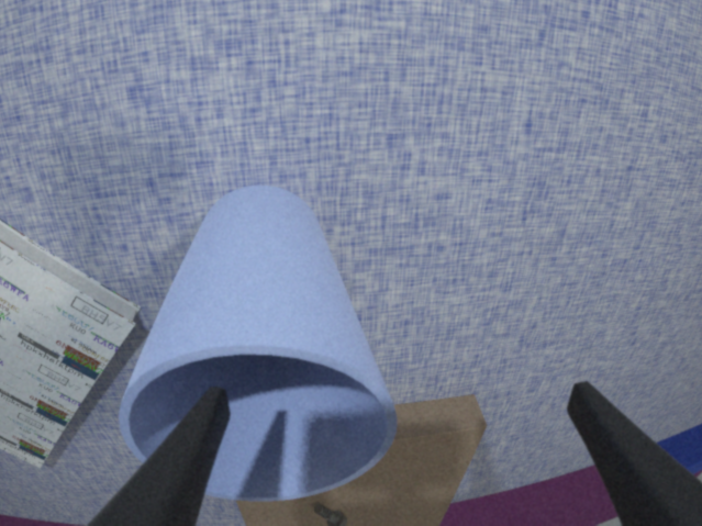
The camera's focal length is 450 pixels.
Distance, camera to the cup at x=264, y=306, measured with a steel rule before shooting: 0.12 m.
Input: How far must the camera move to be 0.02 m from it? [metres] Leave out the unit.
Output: 0.1
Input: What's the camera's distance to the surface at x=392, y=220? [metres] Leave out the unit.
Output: 0.23
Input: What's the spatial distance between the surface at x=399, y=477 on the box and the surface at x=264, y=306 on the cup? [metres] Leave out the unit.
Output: 0.26
